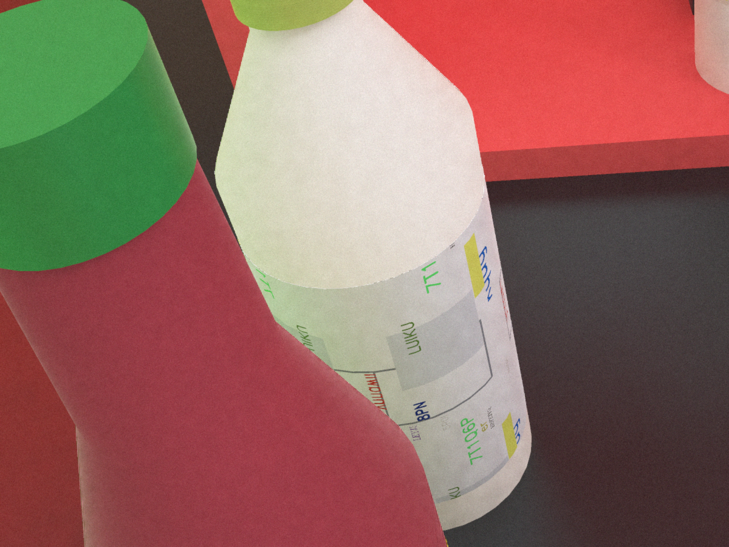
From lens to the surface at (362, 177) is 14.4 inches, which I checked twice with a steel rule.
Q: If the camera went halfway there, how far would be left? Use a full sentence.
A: That would be 7.2 inches.
